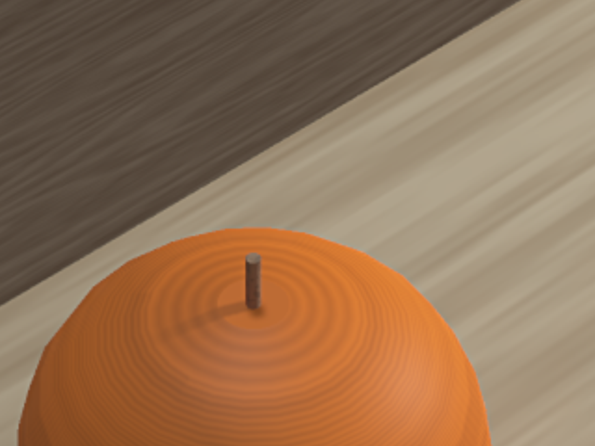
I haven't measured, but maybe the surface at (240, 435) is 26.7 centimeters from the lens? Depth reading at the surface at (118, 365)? around 40.9 centimeters
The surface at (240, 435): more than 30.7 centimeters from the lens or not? yes
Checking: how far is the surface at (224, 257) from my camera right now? around 42.2 centimeters
